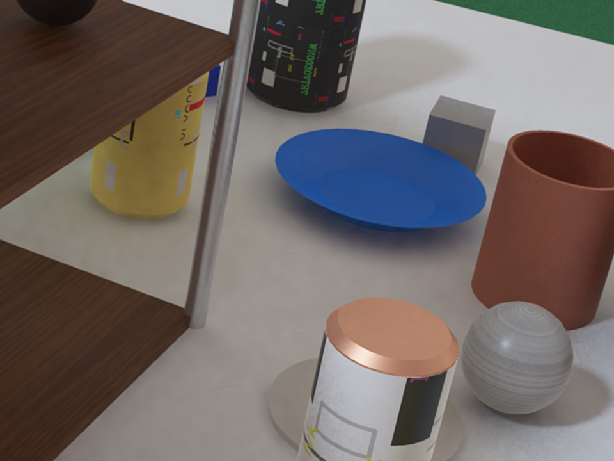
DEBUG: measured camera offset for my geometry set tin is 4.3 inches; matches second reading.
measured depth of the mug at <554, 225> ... 33.2 inches
